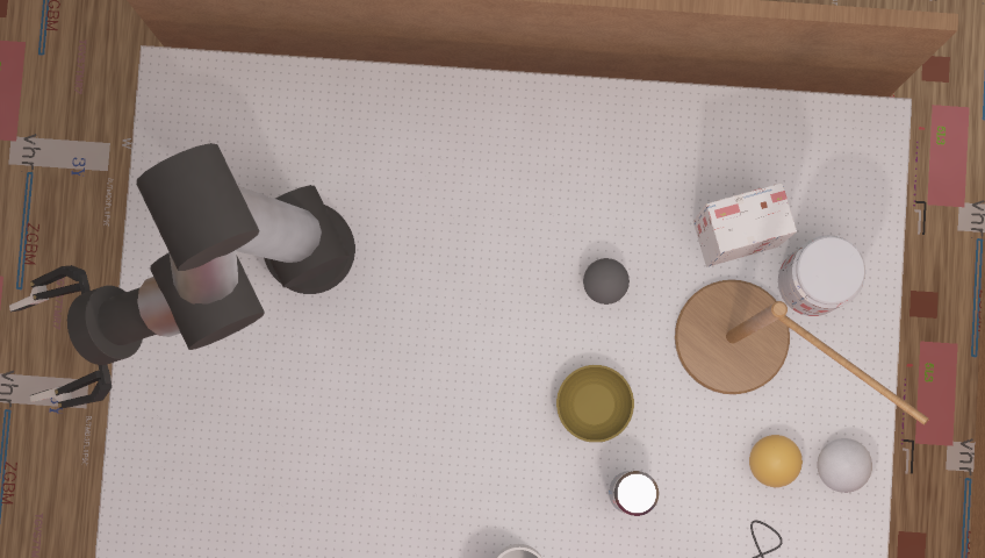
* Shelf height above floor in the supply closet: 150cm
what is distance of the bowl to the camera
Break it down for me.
True span ≈ 9.5 cm
Edge pixels: (556, 403), (633, 403)
Span in pixels = 633 - 556 = 77 px
Focal length ≈ 2000 px
Distance = focal length · true span / span in pixels = 2000 · 9.5 / 77 = 246.8 cm
